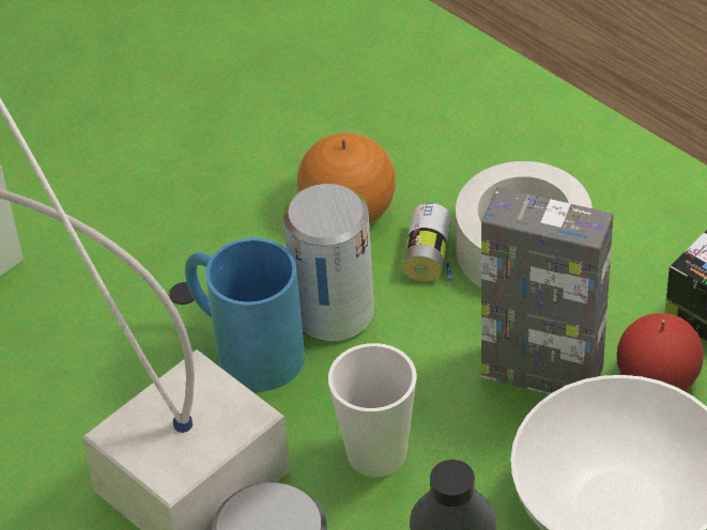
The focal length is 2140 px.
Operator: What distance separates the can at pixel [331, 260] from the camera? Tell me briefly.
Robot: Maybe 1.66m.
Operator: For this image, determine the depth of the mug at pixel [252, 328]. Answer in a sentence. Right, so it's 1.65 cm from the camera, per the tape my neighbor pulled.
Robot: It looks closer to 1.65m, so I'd double-check that 1.65 cm.
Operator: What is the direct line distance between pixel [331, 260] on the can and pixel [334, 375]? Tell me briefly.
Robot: Close to 0.11m.
